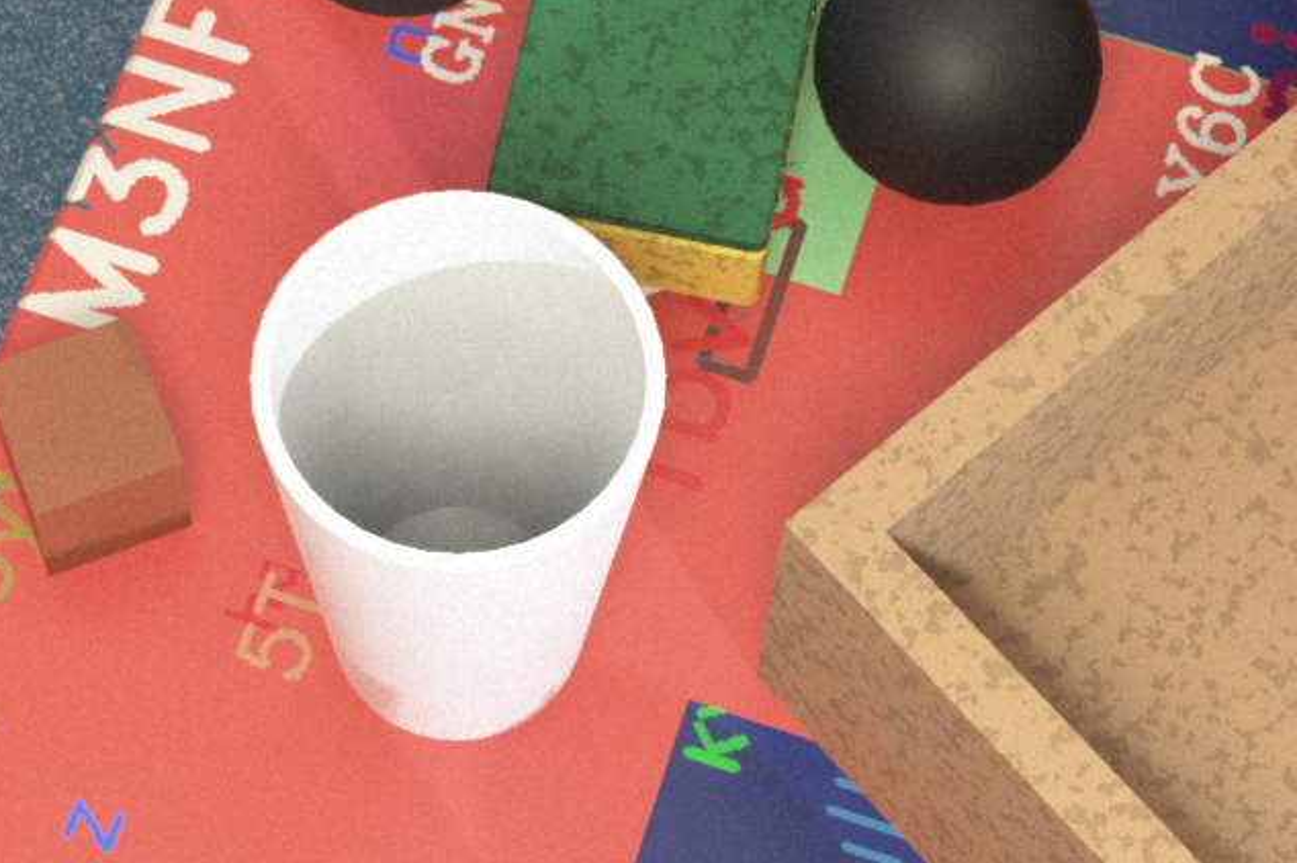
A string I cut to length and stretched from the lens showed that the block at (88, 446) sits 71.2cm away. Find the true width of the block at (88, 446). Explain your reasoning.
Depth = 71.2 cm (your figure)
Opposite edges: (13, 472), (164, 419)
Size in pixels = √((164 - 13)² + (472 - 419)²) = 160 px
Focal length ≈ 3850 px
Real size = depth × size in pixels / focal length = 71.2 × 160 / 3850 = 3.0 cm
